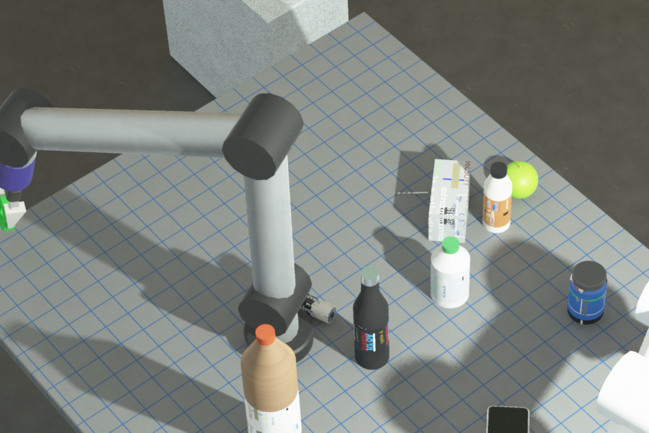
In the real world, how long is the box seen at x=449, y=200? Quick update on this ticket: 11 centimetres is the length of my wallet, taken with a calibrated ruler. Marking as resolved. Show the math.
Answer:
Distance from the camera ≈ 354.6 cm
Edge pixels: (446, 236), (453, 160)
Apparent span = √((453 - 446)² + (236 - 160)²) = 76 px
Focal length ≈ 1960 px
Physical span = distance from the camera · apparent span / focal length = 354.6 · 76 / 1960 = 13.7 cm
